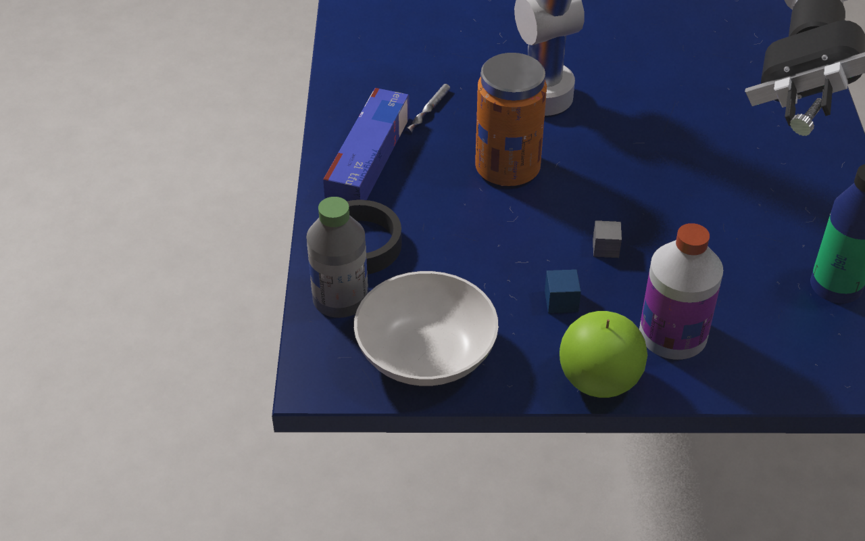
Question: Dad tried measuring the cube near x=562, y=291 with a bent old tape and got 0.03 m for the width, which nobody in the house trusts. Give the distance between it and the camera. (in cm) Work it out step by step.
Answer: True span ~ 3.6 cm
Edge pixels: (544, 291), (580, 290)
Apparent span = sqrt((580 - 544)**2 + (291 - 290)**2) = 36 px
Focal length ~ 1270 px
Distance from the camera = focal length * true span / apparent span = 1270 * 3.6 / 36 = 127.0 cm
